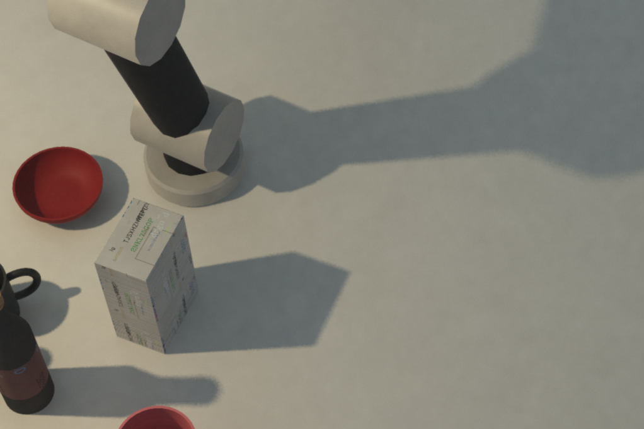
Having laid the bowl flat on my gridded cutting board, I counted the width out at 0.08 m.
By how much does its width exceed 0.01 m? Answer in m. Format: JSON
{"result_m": 0.07}
